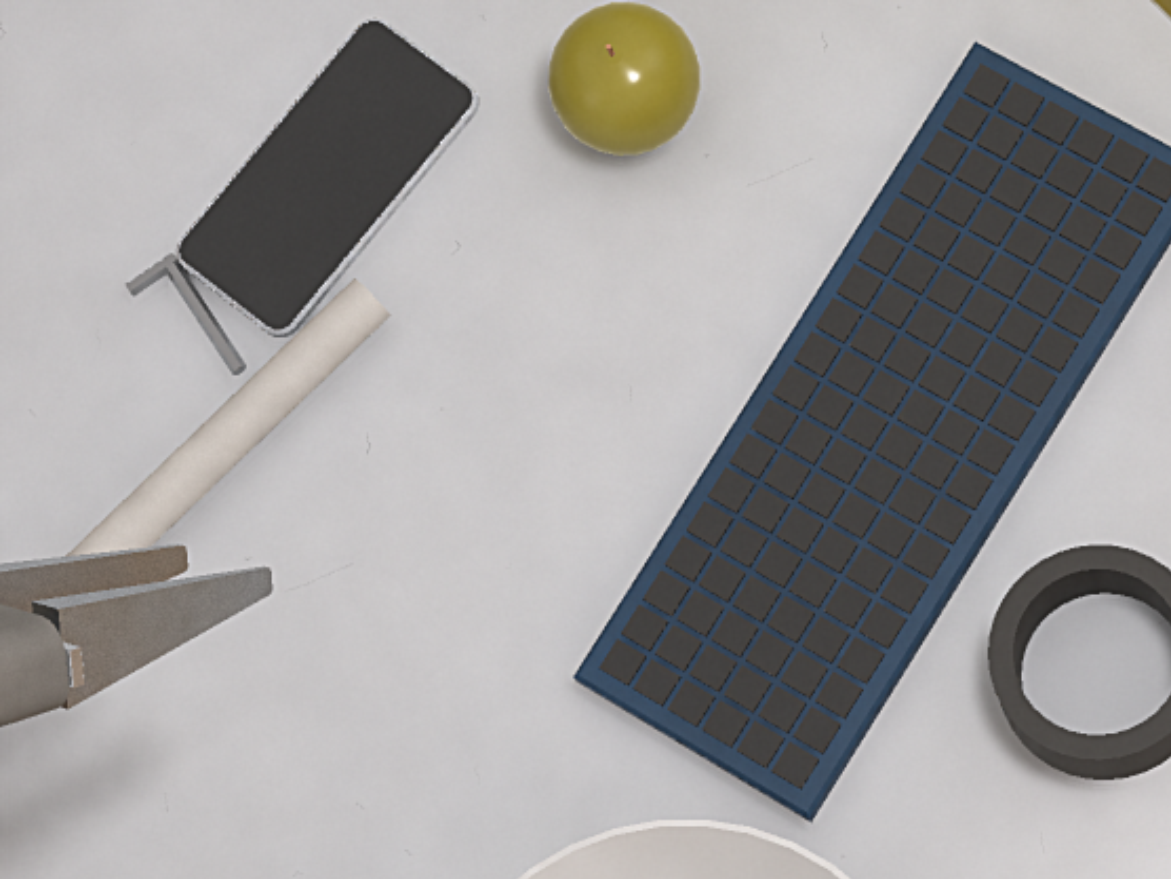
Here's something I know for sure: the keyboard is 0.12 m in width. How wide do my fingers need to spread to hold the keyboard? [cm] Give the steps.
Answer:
True span = 12.0 cm (given)
Answer: 12.0 cm
